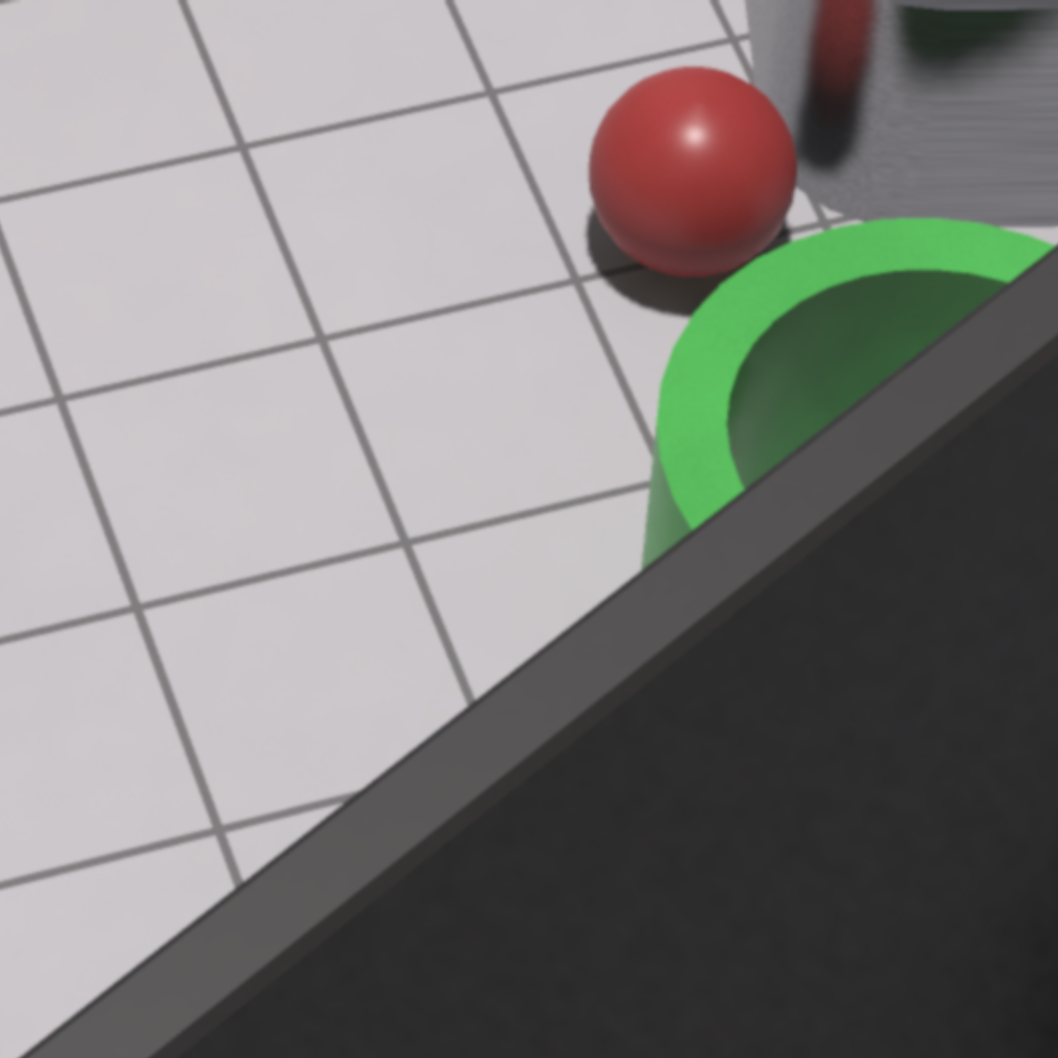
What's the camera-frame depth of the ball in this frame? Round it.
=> In camera coordinates, the ball has a depth of 90 cm.
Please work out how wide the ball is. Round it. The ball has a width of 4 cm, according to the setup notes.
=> The width across the ball works out to 4 cm.
